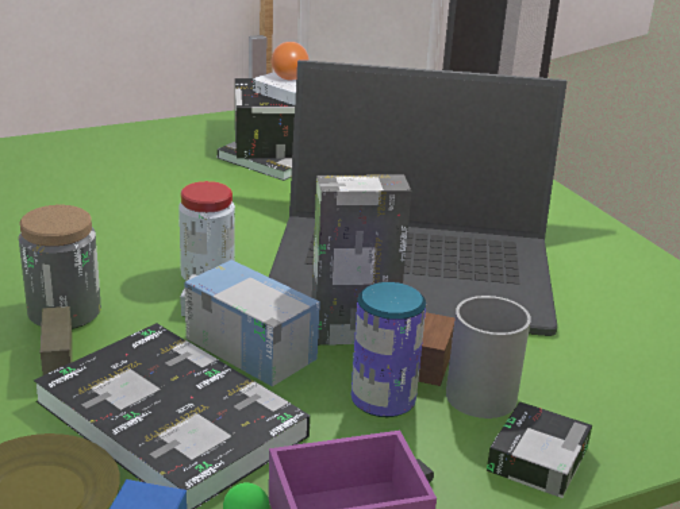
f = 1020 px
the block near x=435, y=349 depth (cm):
104
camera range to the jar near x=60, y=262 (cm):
107
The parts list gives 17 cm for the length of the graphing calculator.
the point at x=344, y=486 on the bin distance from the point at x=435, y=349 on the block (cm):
20
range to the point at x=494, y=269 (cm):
127
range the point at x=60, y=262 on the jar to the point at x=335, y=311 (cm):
30
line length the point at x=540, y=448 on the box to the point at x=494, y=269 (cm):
37
